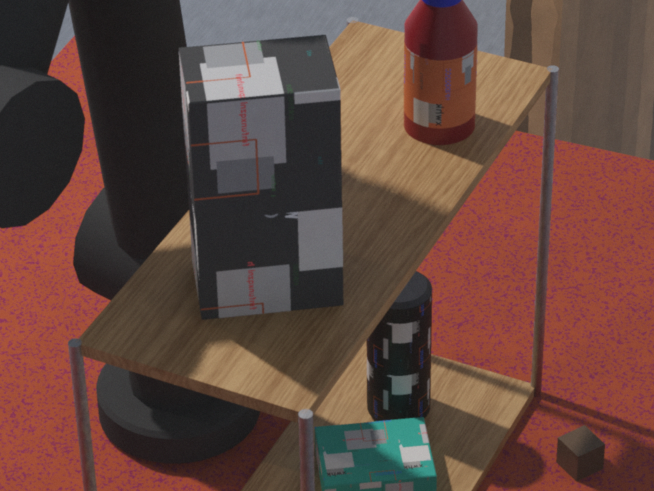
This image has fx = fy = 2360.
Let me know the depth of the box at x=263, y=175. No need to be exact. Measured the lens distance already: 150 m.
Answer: About 151 centimeters, going by the photo. Is 150 m a typo?
